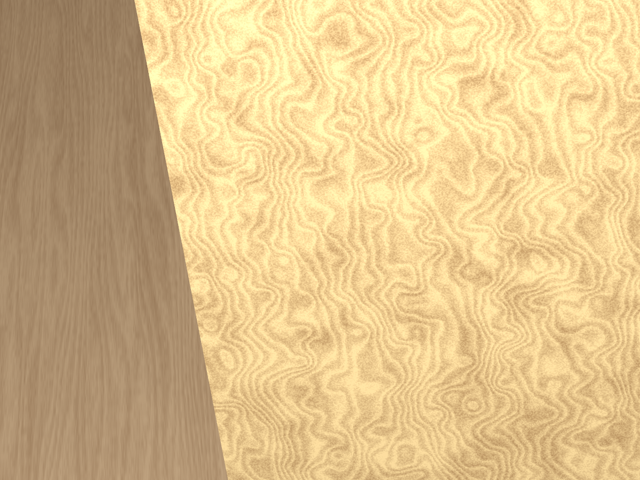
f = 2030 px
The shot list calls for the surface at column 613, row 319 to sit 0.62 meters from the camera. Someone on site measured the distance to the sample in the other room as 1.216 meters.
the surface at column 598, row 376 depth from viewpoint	0.68 meters
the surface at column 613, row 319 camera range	0.665 meters
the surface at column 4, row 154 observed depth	1.394 meters
